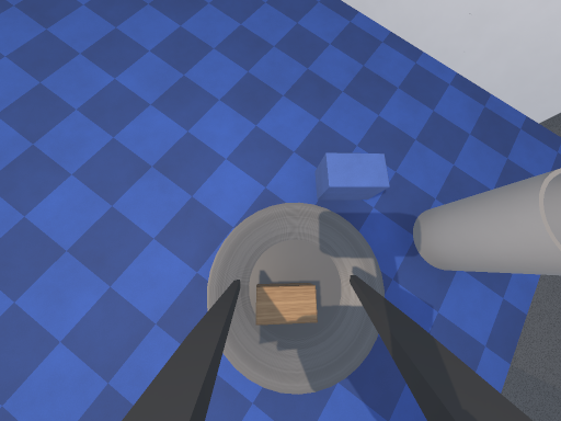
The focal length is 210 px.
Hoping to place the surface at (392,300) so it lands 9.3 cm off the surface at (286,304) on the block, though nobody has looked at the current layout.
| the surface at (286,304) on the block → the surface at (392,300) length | 11.6 cm. |
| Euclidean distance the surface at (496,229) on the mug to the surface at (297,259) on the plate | 15.4 cm. |
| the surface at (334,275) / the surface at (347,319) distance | 4 cm. |
